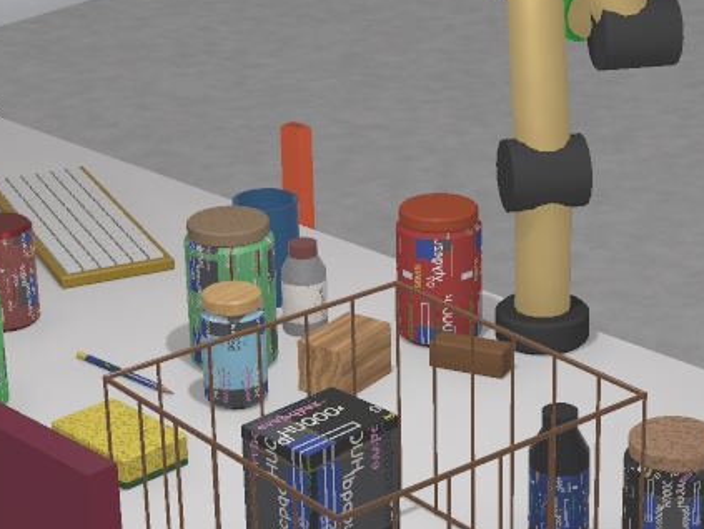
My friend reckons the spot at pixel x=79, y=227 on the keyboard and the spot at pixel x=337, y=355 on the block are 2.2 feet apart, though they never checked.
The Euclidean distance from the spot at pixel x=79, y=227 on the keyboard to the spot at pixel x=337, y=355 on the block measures 1.8 feet.
